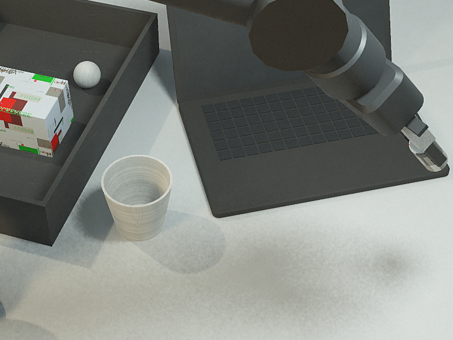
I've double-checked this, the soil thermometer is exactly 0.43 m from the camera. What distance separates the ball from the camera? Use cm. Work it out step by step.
Real size ≈ 3.8 cm
Endpoints: (77, 65), (96, 83)
Size in pixels = √((96 - 77)² + (83 - 65)²) = 26 px
Focal length ≈ 970 px
Depth = focal length × real size / size in pixels = 970 × 3.8 / 26 = 141.8 cm
